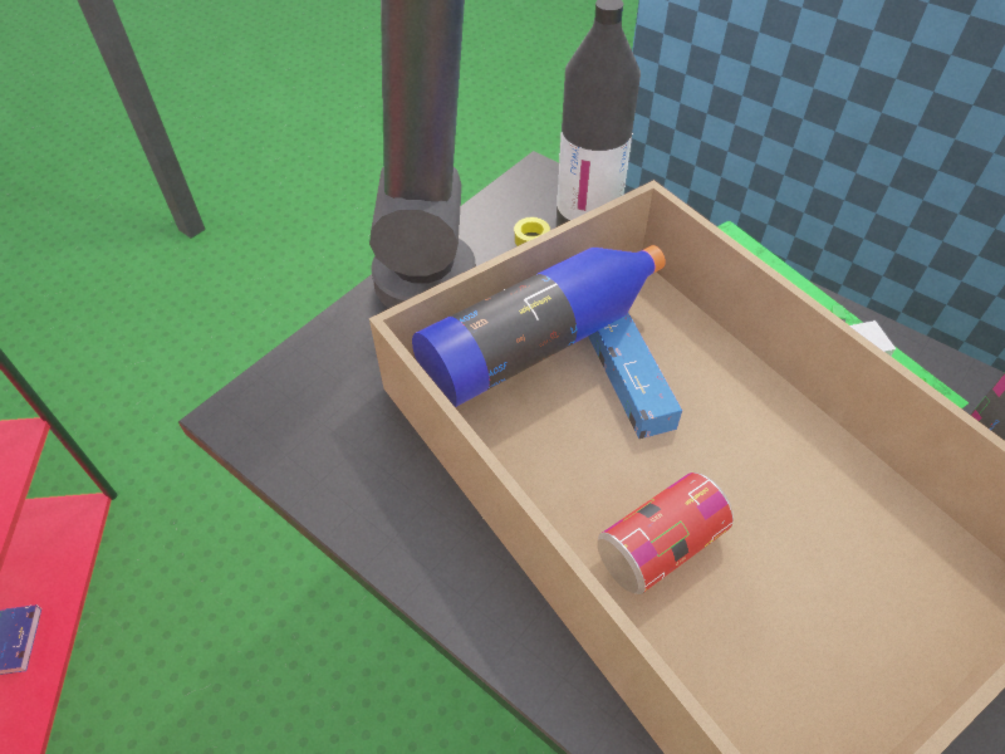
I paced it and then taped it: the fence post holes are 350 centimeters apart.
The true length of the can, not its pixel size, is 13.1 centimeters.
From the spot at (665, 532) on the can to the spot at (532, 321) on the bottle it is 25.1 centimeters.
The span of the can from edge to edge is 6.3 centimeters.
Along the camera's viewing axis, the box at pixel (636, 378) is 84.6 centimeters out.
